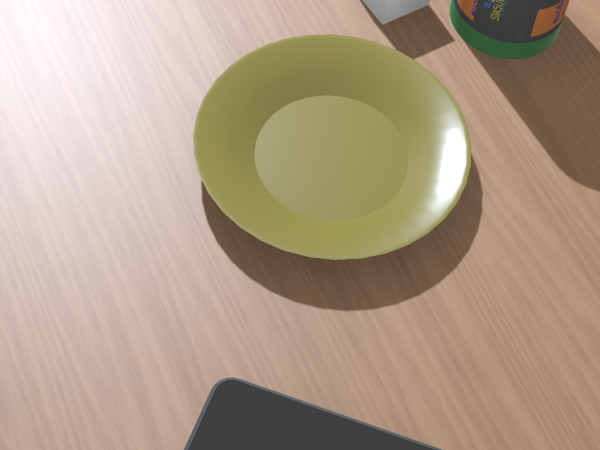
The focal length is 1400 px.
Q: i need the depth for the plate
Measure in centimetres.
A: 78.2 cm.
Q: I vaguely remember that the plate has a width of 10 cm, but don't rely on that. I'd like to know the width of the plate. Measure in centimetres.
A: Around 15.1 cm, I'd say.
